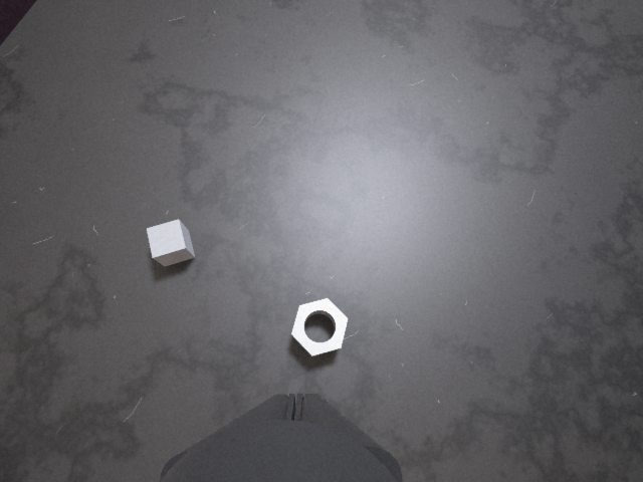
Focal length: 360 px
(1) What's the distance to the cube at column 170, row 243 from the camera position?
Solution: ~239 millimetres
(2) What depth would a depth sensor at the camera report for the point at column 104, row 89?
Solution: ~304 millimetres
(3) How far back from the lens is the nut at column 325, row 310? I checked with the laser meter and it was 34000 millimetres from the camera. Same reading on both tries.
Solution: I think there's been a mix-up: it looks like 233 millimetres, not 34000 millimetres.
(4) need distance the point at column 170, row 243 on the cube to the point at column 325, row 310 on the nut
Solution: ~111 millimetres
